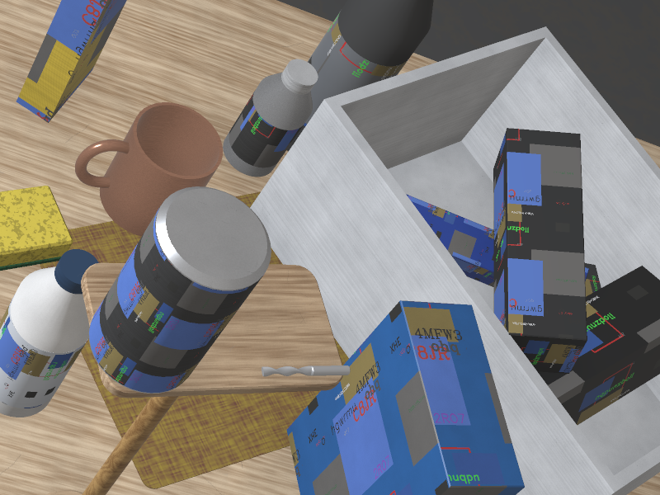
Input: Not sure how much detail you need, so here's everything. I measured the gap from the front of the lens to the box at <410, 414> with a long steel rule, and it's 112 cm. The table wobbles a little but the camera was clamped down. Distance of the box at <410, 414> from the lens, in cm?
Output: 112
